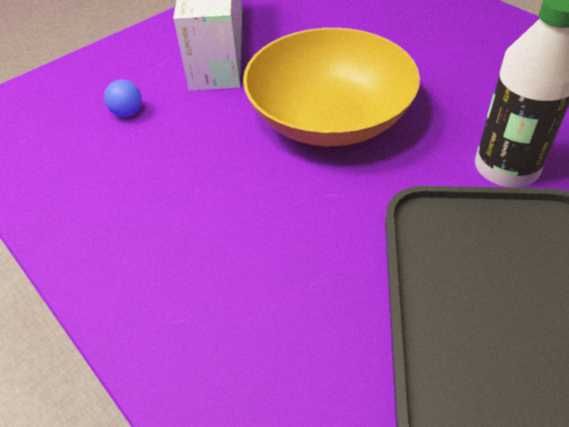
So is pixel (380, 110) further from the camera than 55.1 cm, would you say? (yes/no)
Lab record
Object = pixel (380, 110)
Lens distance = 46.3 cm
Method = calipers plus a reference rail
No

